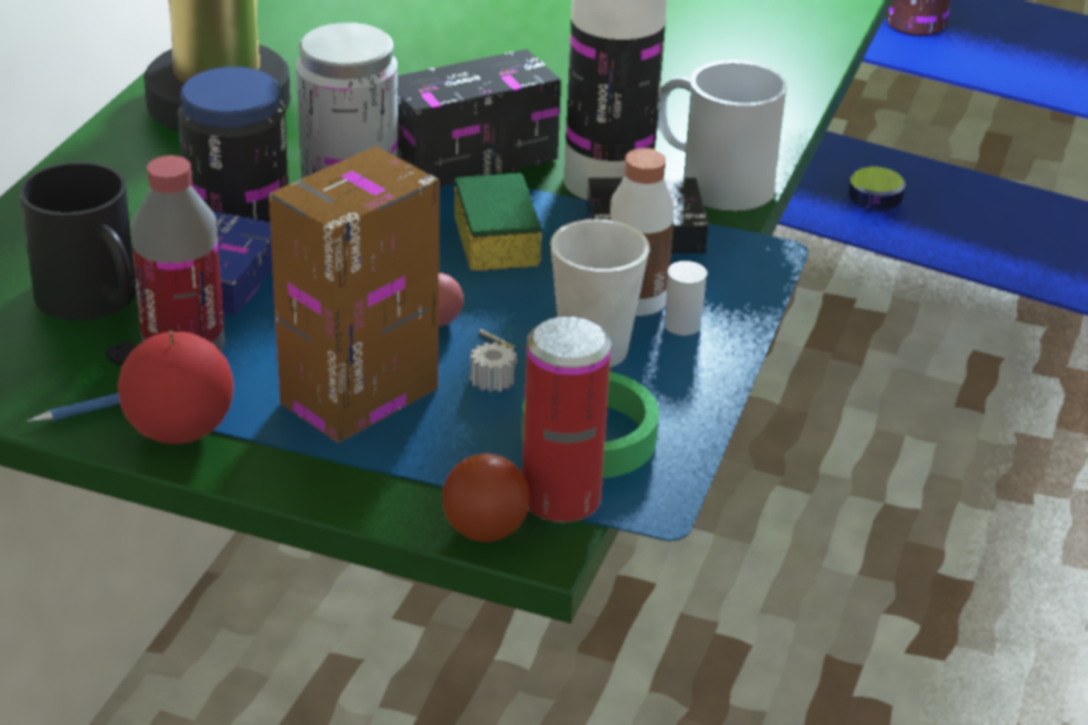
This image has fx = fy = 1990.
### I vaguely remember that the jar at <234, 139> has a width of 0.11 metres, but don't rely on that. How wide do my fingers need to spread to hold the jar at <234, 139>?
0.08 metres.

